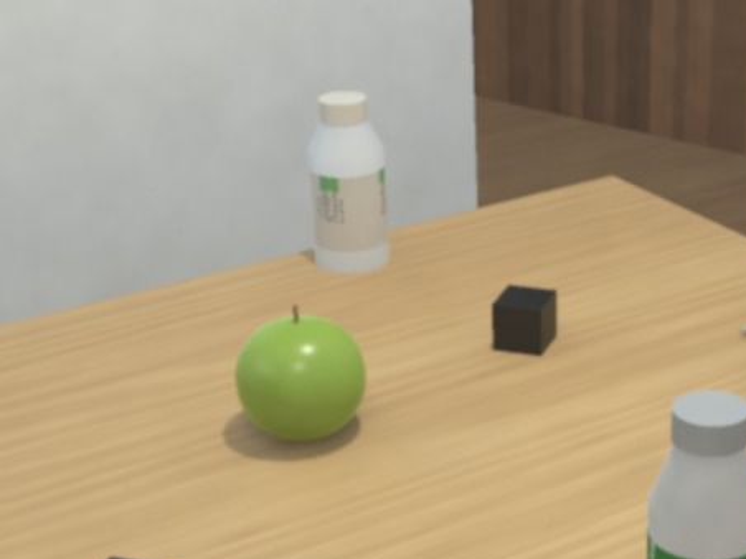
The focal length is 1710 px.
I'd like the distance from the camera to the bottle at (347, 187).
1.088 m.

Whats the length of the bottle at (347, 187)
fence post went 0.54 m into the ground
0.116 m.

